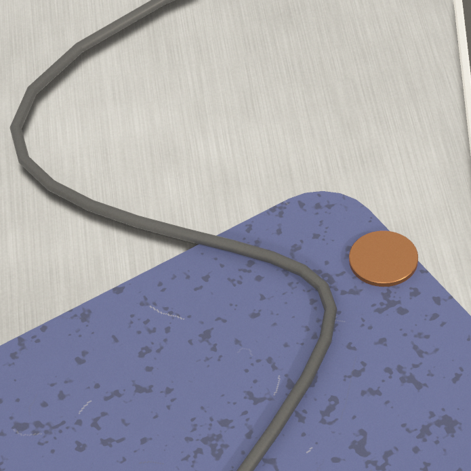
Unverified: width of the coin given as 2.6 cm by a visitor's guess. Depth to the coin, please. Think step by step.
Actual size ≈ 2.0 cm
Edge pixels: (349, 258), (417, 258)
Size in the image = 417 - 349 = 68 px
Focal length ≈ 1610 px
Distance = focal length * actual size / size in the image = 1610 * 2.0 / 68 = 47.4 cm
